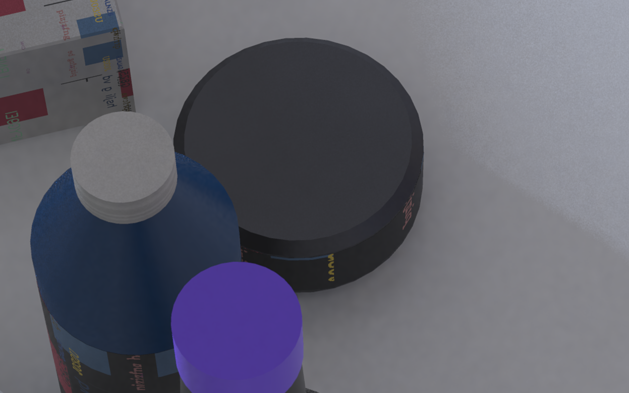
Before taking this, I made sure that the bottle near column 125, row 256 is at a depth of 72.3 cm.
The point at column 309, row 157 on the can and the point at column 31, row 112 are 8.4 cm apart.
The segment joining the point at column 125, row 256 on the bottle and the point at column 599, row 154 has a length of 19.2 cm.
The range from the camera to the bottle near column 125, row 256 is 72.3 cm.
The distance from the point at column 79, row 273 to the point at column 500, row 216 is 16.7 cm.
